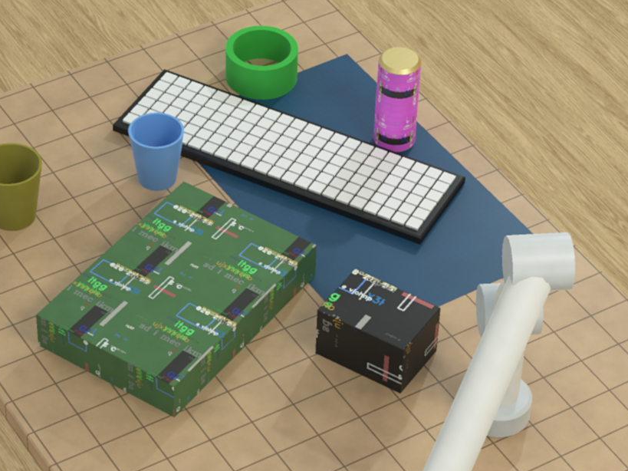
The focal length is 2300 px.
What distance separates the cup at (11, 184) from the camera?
Roughly 9 ft from the viewpoint.
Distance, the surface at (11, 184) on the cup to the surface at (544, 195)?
About 5.4 ft.
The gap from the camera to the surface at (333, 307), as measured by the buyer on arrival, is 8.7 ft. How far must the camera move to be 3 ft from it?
Going by the figure you gave, it's 5.7 ft.
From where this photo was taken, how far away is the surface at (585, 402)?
The depth is 8.7 ft.
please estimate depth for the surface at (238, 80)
That's 9.9 ft.
